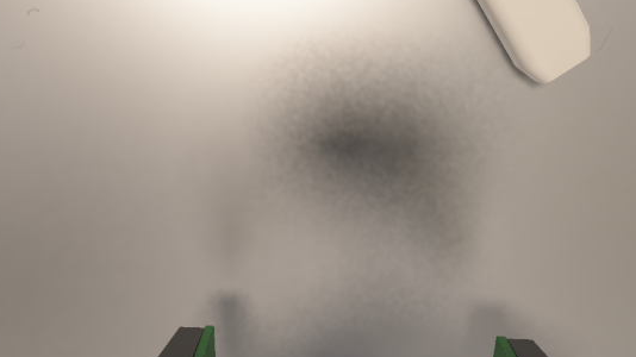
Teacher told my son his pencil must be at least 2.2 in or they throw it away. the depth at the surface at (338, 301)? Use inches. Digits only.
6.4
